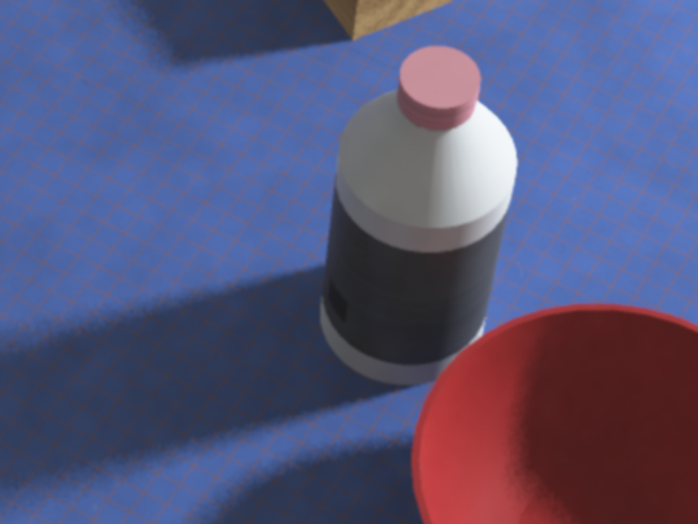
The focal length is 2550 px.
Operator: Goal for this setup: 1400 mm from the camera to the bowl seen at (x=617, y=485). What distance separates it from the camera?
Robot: 1034 mm.
